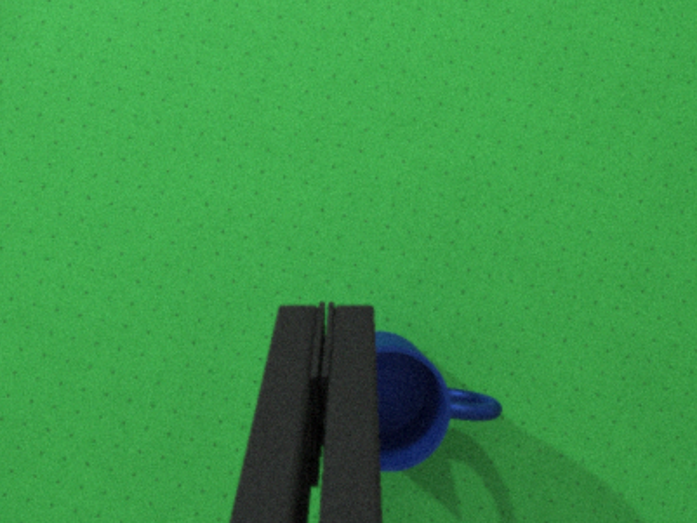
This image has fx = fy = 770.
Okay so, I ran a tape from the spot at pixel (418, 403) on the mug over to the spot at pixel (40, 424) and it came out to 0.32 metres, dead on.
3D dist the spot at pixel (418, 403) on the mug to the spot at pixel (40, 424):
0.32 metres
